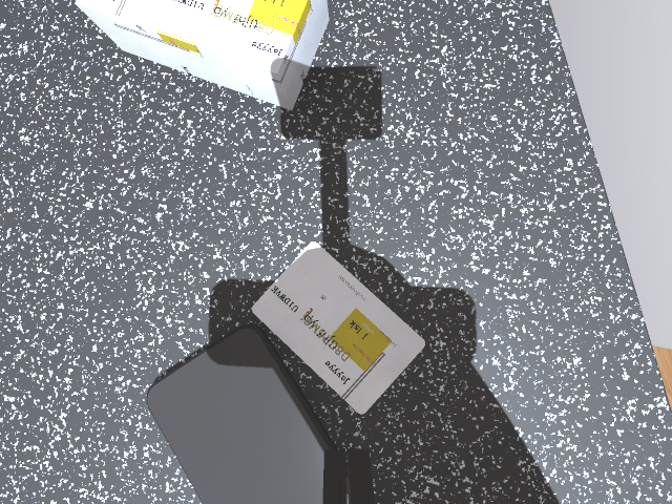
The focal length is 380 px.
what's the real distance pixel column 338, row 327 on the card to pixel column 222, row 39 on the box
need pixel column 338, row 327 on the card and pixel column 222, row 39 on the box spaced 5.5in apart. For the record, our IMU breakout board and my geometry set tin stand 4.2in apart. Close to 6.3in.
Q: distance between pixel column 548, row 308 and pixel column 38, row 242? Around 11.8in, point to point.
